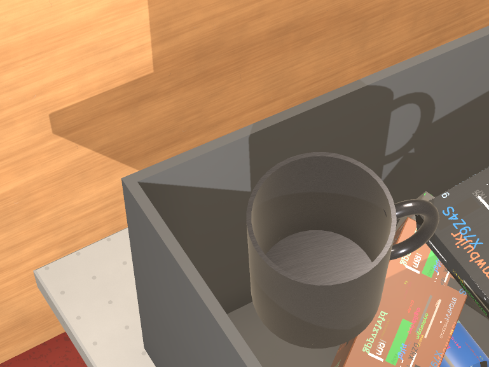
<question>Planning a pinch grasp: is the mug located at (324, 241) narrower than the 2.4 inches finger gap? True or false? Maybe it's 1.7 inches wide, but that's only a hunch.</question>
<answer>False</answer>
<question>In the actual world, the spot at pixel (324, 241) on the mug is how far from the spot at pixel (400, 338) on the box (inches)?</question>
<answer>3.4 inches</answer>
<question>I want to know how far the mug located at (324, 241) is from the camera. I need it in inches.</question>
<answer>29.6 inches</answer>
